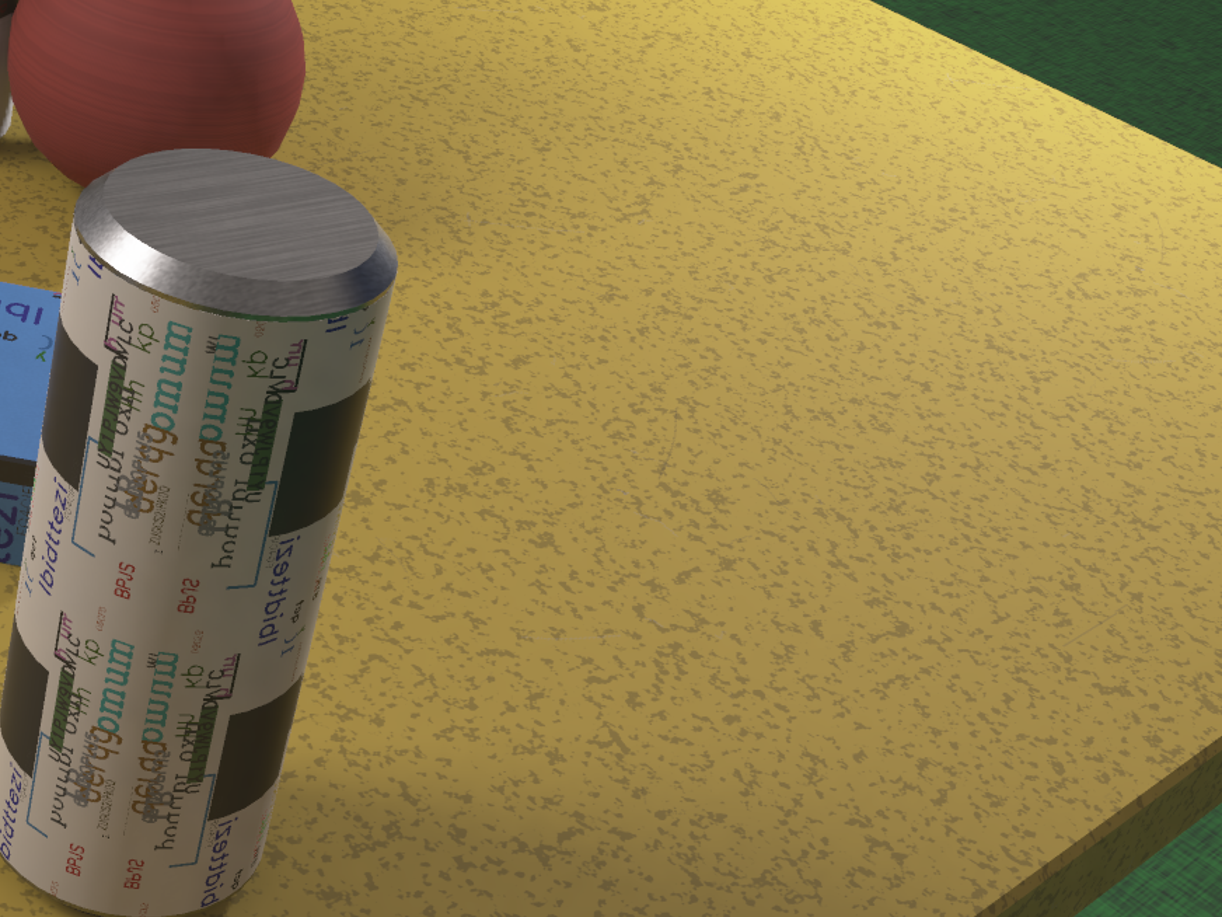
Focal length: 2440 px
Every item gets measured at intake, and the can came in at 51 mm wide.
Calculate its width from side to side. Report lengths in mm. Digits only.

51

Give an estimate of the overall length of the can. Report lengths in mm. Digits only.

139

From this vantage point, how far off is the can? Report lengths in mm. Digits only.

394

